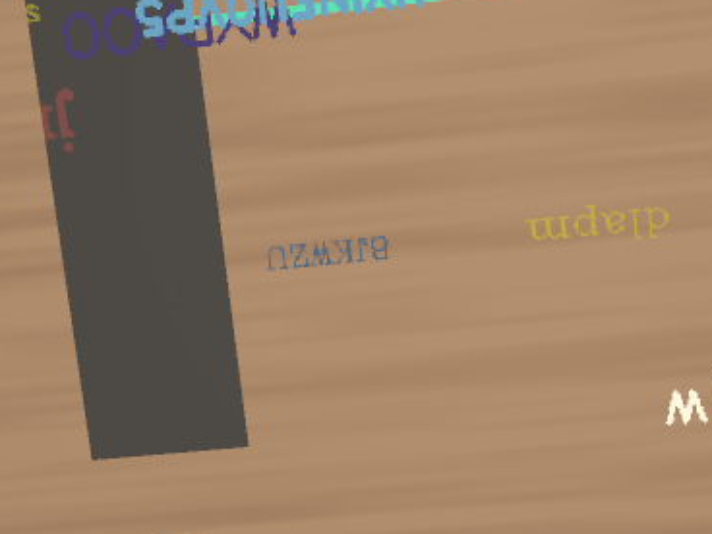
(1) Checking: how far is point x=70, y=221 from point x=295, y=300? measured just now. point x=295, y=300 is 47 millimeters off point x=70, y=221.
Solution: 47 millimeters
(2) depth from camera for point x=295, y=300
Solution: 238 millimeters
